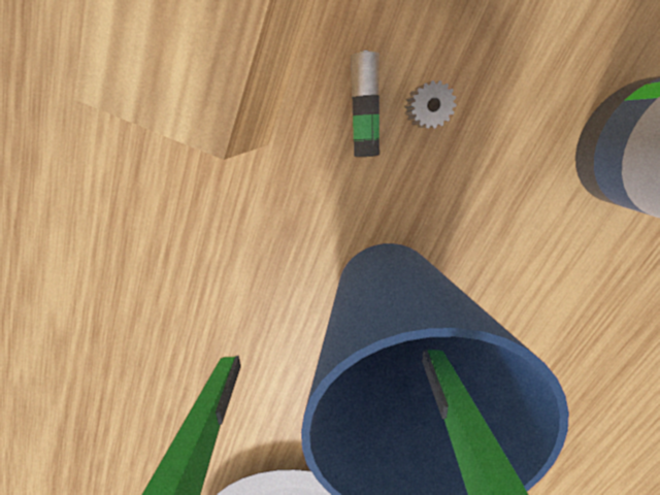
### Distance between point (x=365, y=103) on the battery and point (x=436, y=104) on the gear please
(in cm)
about 3.7 cm

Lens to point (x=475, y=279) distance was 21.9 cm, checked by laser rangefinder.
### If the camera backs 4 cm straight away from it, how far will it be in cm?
25.9 cm

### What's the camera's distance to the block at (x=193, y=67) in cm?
about 10.6 cm

